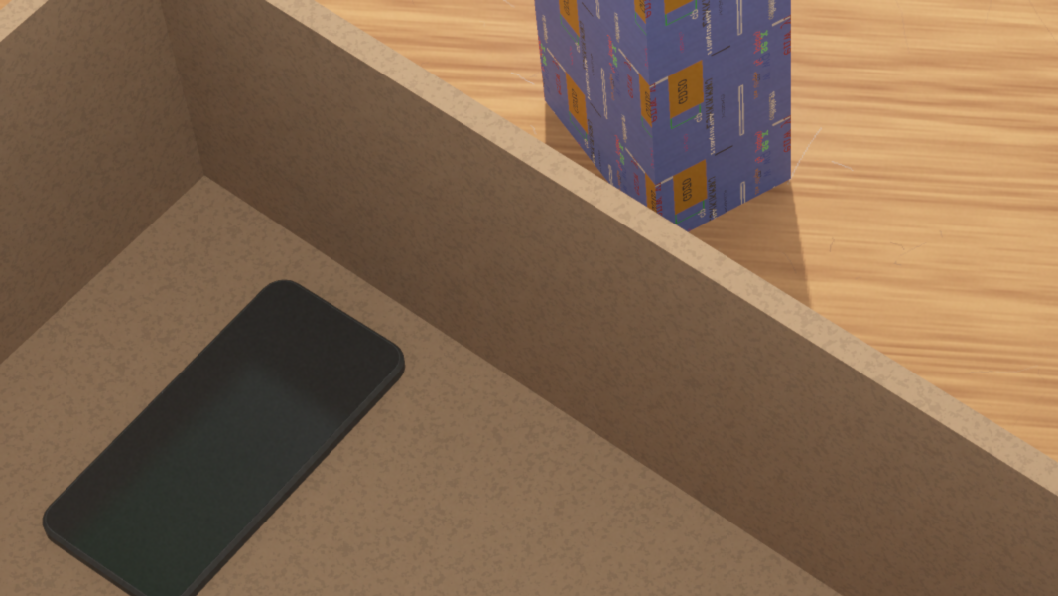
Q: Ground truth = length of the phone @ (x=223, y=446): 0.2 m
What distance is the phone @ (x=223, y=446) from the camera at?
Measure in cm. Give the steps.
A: Actual size ≈ 20.0 cm (your figure)
Edge pixels: (100, 574), (345, 313)
Size in the image = √((345 − 100)² + (574 − 313)²) = 358 px
Focal length ≈ 3100 px
Distance from the camera = focal length × actual size / size in the image = 3100 × 20.0 / 358 = 173.2 cm
